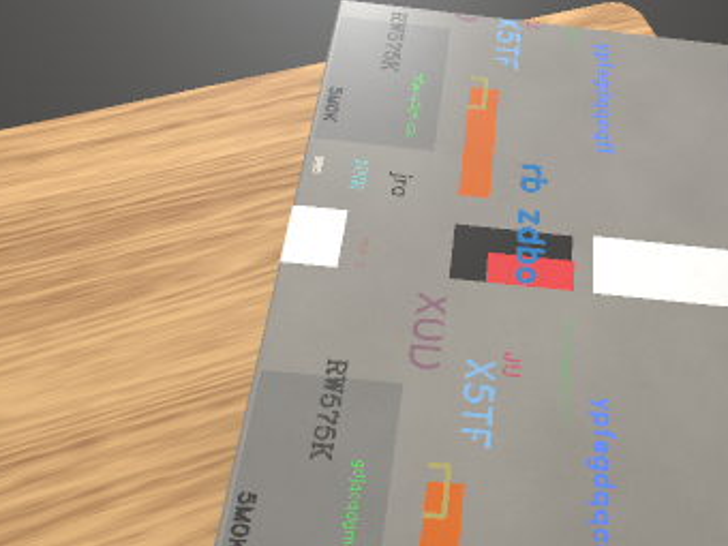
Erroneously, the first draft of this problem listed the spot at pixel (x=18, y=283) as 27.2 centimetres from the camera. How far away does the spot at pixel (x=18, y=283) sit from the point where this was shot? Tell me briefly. Around 25.9 centimetres.
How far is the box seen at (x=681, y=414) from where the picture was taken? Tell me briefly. 18 centimetres or so.
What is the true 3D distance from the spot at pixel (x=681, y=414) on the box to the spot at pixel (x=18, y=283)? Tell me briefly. roughly 19 centimetres
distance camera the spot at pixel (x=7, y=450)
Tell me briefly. Looks like 23.2 centimetres.
